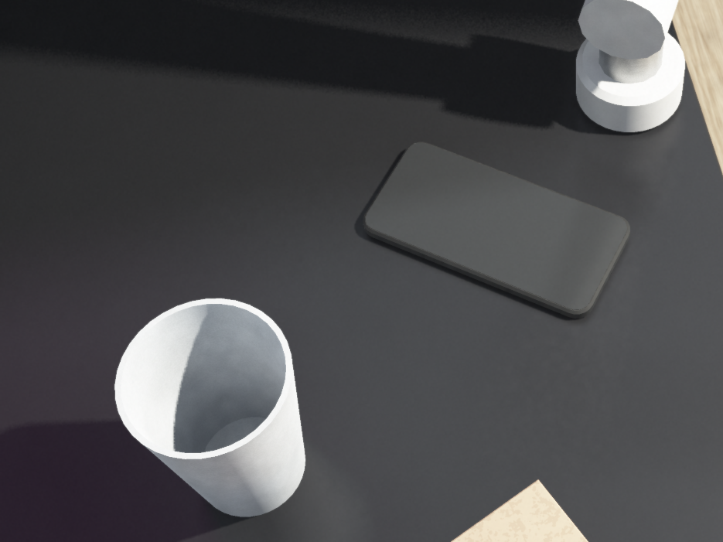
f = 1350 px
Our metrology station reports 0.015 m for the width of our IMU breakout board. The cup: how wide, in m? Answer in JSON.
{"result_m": 0.083}
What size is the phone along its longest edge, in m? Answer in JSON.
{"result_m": 0.152}
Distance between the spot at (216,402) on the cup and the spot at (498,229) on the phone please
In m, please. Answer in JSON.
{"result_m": 0.197}
